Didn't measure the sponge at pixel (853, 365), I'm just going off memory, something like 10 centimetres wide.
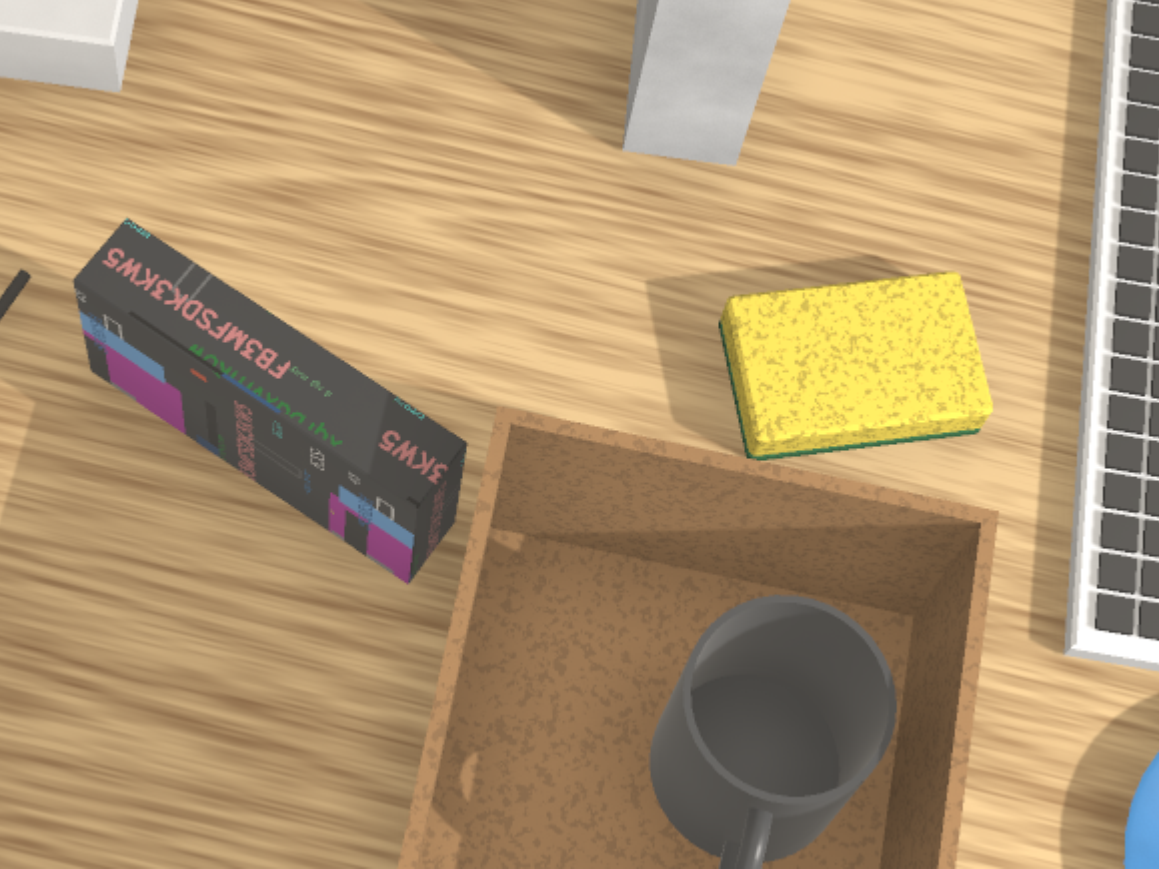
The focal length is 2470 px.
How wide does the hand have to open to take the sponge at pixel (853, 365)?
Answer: About 7.4 centimetres across.
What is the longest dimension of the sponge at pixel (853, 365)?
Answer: I make the sponge at pixel (853, 365) about 11.2 centimetres.
